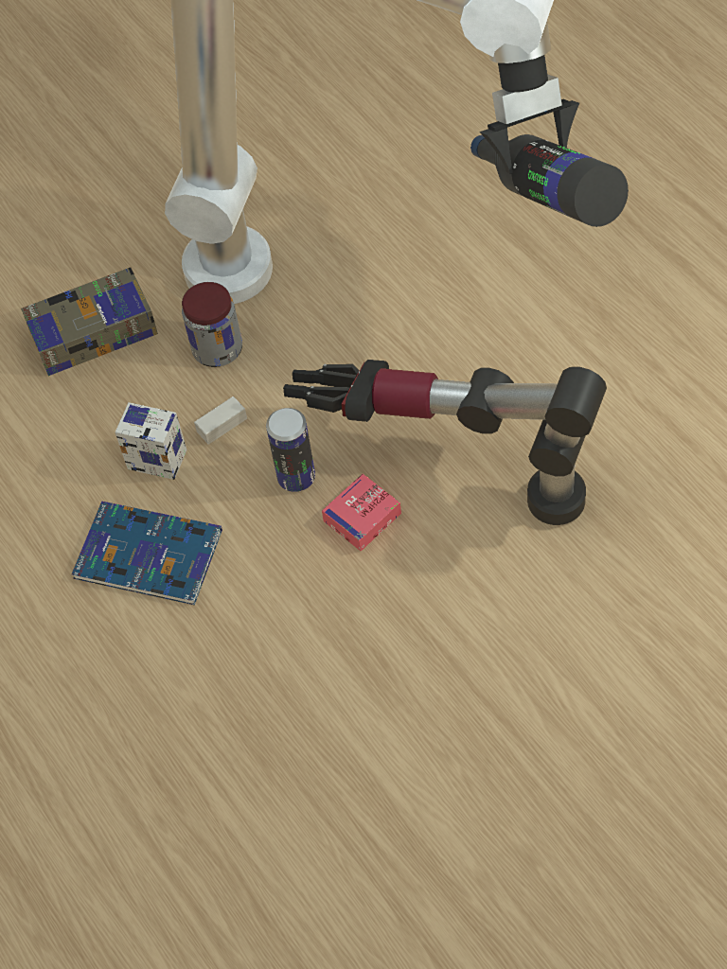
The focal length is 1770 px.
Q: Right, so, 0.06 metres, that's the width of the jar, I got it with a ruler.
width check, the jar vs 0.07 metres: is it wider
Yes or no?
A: No
